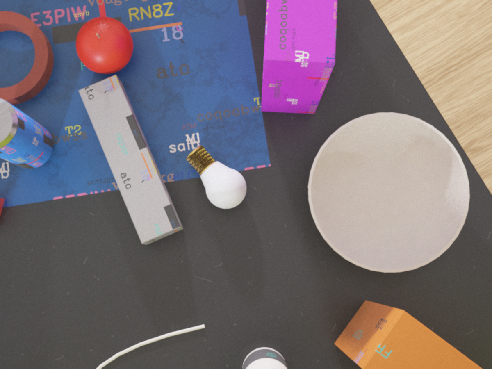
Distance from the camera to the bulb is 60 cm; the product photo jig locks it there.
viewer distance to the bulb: 60 cm.
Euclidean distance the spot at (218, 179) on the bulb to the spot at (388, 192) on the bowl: 15.3 cm.
